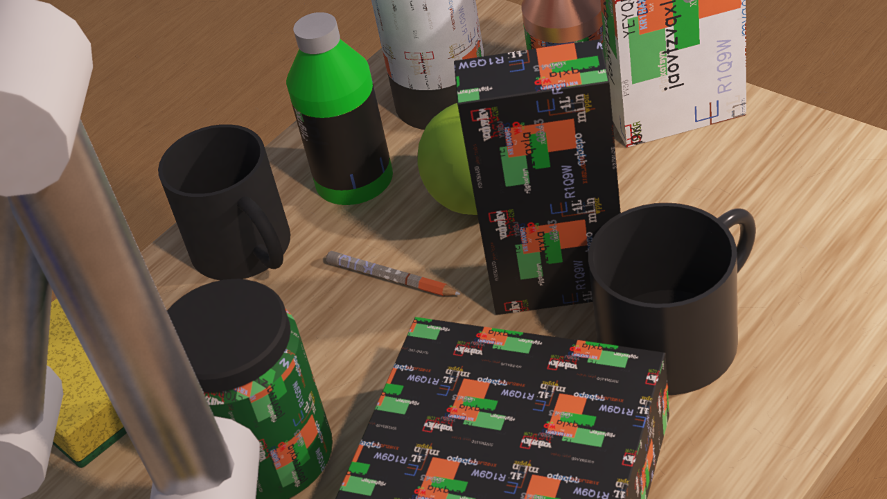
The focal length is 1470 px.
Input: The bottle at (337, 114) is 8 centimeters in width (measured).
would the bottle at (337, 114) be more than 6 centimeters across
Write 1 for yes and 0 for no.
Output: 1
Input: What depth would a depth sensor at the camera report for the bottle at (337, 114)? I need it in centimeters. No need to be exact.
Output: 140
